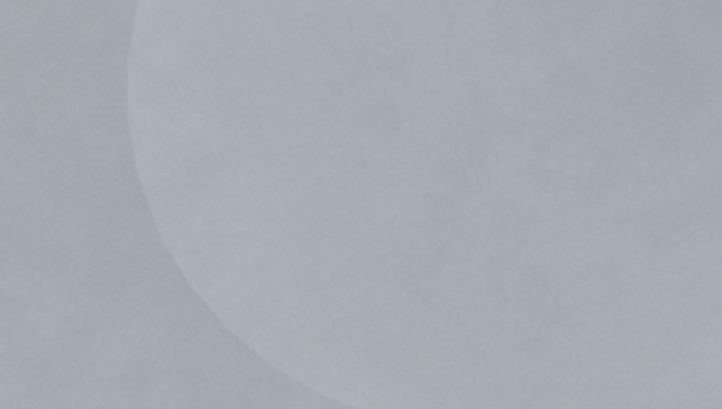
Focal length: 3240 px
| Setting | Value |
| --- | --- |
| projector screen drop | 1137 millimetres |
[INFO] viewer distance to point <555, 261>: 534 millimetres
